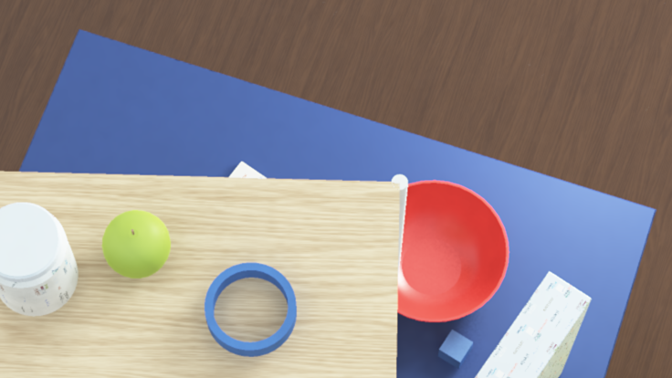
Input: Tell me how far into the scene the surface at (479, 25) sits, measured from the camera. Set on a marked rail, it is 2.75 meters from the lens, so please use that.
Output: 2.75 meters
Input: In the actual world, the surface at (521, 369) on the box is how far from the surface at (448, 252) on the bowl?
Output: 0.31 meters
